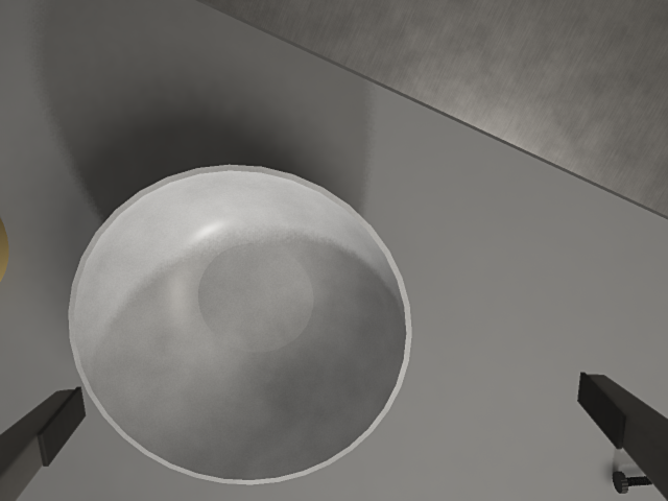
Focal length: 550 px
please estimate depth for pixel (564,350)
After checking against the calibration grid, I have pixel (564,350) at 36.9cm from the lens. 36.9cm
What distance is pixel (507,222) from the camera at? 34.7cm
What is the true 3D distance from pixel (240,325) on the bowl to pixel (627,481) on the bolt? 29cm
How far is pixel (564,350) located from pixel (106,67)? 33.9cm
